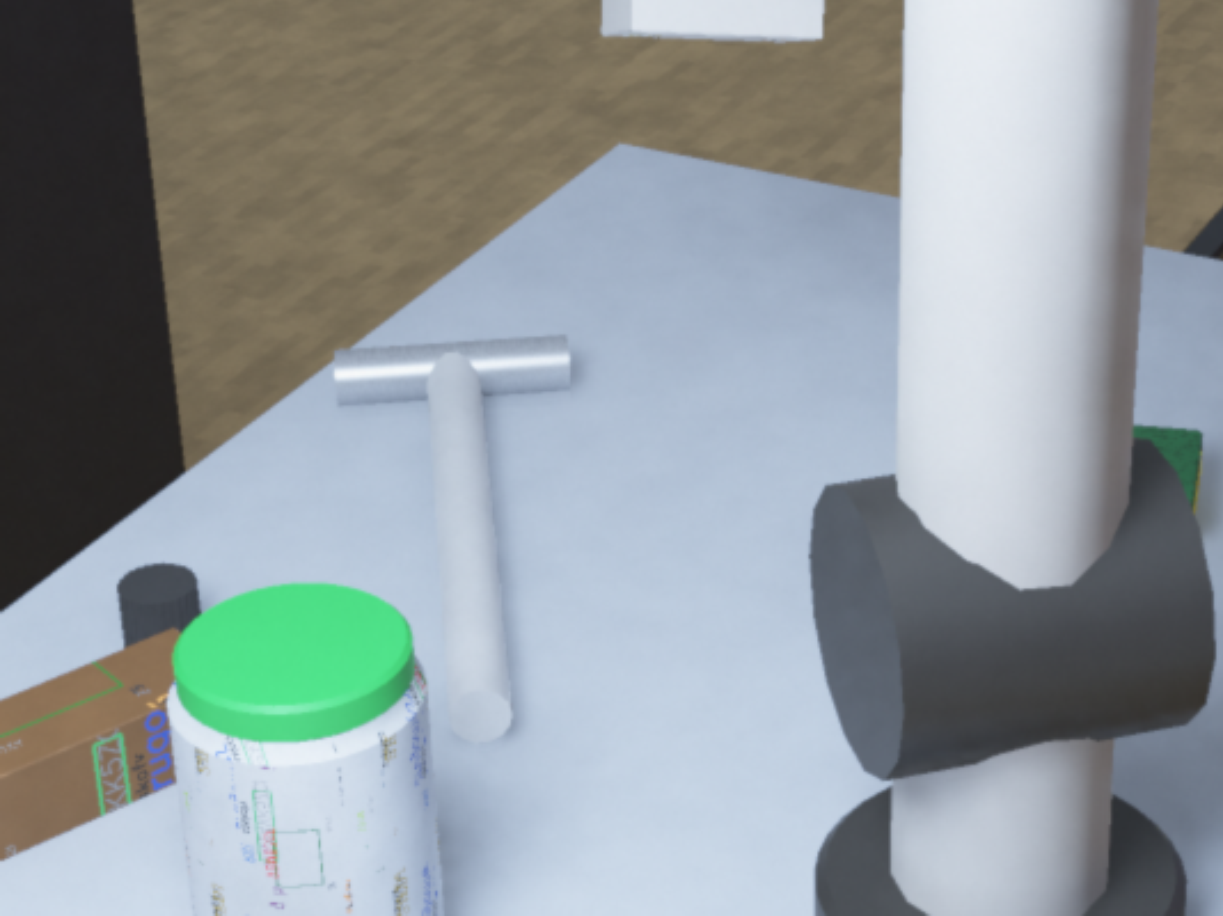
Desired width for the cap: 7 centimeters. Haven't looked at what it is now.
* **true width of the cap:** 3 centimeters
